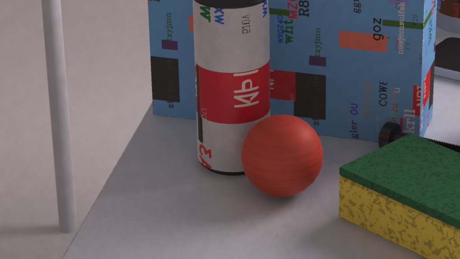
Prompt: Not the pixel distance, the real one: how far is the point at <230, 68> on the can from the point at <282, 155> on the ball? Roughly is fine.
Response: ~7 cm

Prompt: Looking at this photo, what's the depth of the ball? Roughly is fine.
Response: ~92 cm

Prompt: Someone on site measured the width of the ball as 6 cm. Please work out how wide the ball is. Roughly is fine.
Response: 6 cm

